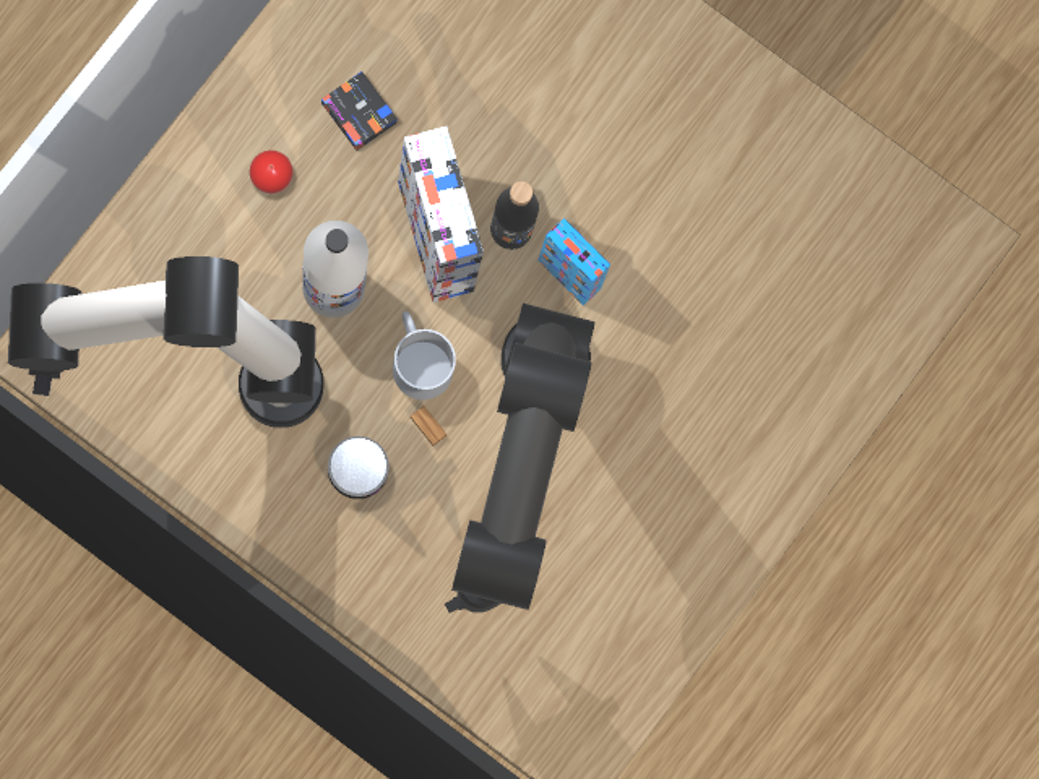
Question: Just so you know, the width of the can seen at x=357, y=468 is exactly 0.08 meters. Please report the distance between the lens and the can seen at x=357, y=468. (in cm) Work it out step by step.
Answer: Real span = 8.0 cm (as stated)
Opposite edges: (336, 488), (378, 446)
Apparent span = sqrt((378 - 336)**2 + (488 - 446)**2) = 59 px
Focal length ~ 3900 px
Depth = focal length * real span / apparent span = 3900 * 8.0 / 59 = 528.8 cm
